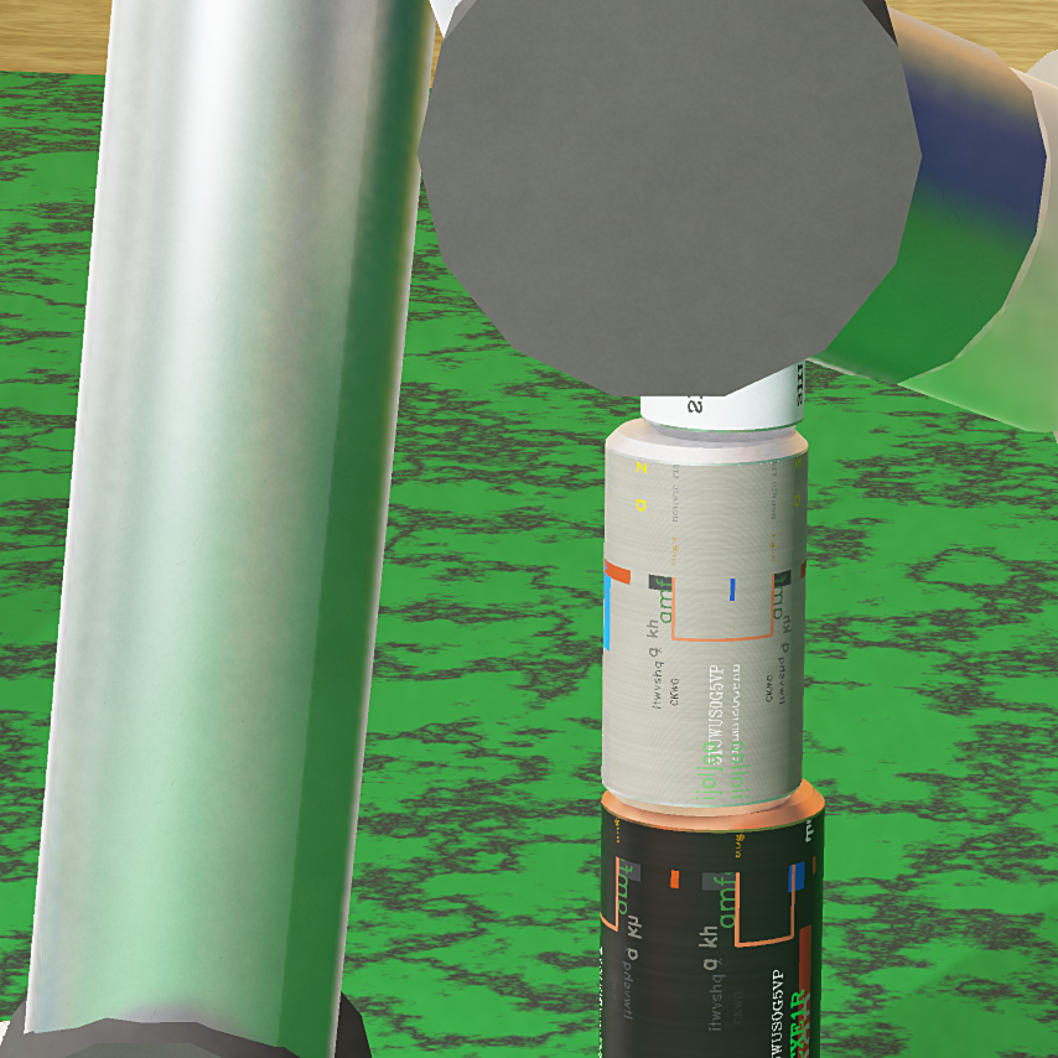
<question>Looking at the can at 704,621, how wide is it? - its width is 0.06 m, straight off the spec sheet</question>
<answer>0.06 m</answer>
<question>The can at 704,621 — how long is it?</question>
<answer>0.11 m</answer>
